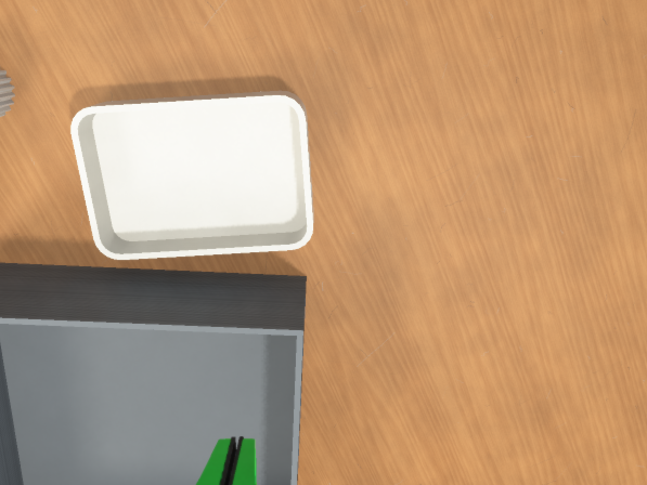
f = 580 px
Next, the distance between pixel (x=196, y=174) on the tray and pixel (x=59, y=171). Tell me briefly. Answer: About 9 cm, straight-line.
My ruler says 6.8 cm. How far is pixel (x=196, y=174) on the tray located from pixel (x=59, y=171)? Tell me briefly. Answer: From what you told me, 6.8 cm.
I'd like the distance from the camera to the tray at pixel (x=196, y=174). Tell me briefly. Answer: Depth: 28.2 cm.
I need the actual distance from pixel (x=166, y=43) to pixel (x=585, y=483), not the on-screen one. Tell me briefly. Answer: I get 34.6 cm.
